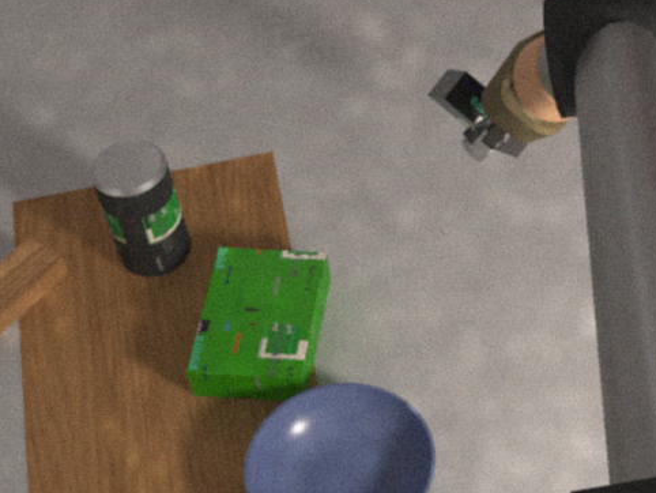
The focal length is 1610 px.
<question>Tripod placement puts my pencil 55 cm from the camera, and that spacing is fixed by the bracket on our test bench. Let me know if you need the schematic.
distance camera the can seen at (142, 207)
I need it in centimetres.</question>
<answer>142.2 cm</answer>
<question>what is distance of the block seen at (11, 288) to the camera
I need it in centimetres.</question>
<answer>148.5 cm</answer>
